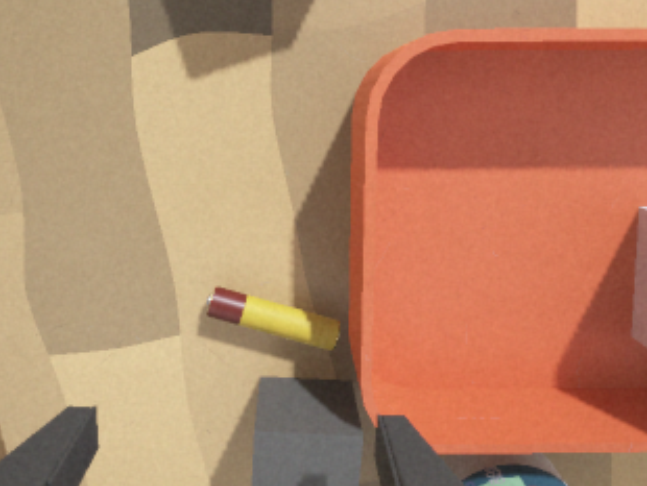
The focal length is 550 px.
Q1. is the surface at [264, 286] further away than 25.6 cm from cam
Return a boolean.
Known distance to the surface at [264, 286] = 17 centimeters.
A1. false

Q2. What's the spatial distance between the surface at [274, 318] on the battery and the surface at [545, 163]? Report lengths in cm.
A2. 9 cm

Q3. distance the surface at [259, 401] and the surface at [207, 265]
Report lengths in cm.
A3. Straight line: 4.3 cm.

